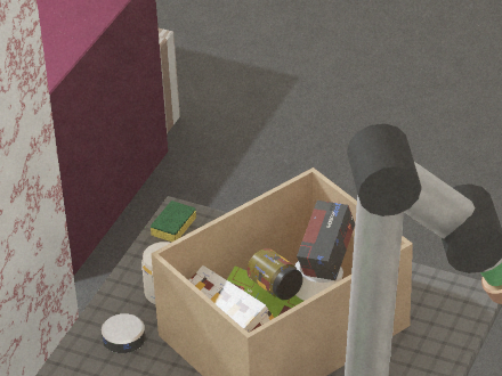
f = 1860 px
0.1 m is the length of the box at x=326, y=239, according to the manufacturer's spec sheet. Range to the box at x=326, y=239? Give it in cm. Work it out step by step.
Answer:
Physical size = 10.0 cm (given)
Opposite edges: (313, 276), (338, 204)
Size in the image = √((338 - 313)² + (276 - 204)²) = 76 px
Distance = focal length × physical size / size in the image = 1860 × 10.0 / 76 = 244.7 cm
